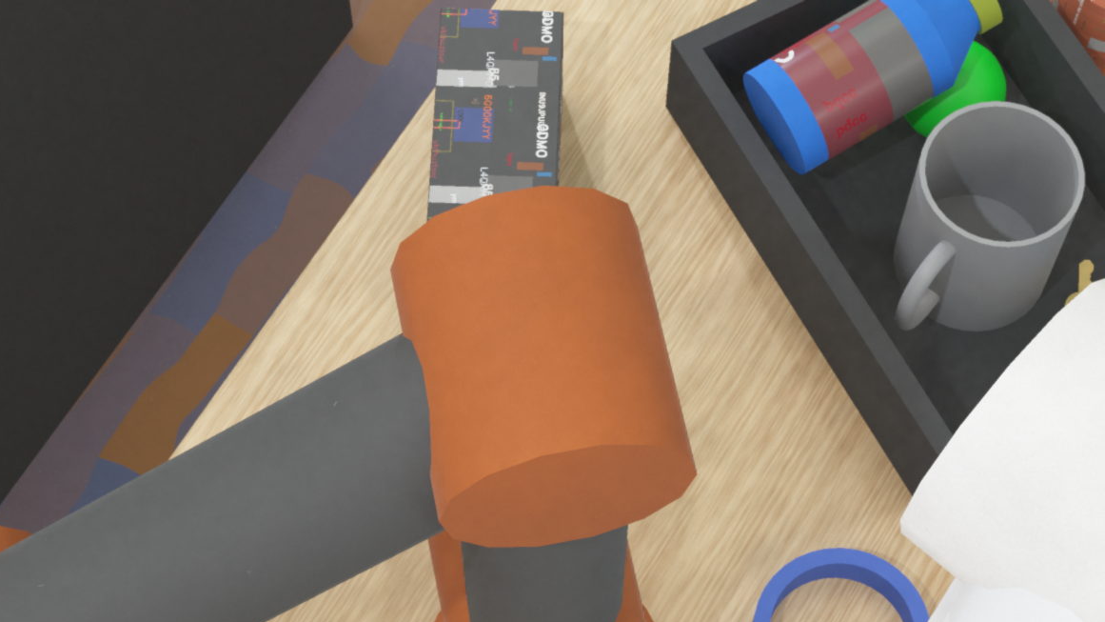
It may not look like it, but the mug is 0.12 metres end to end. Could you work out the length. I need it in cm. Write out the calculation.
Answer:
Actual span ≈ 12.0 cm (your figure)
So the length is 12.0 cm.
